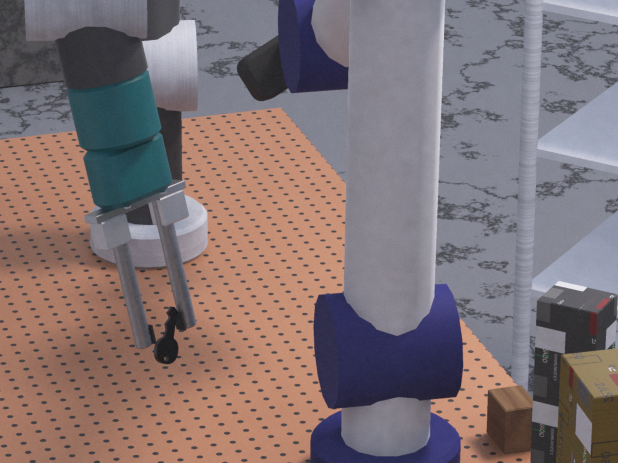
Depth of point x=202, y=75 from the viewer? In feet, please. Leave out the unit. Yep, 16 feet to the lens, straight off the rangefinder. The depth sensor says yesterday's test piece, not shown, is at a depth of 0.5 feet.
16
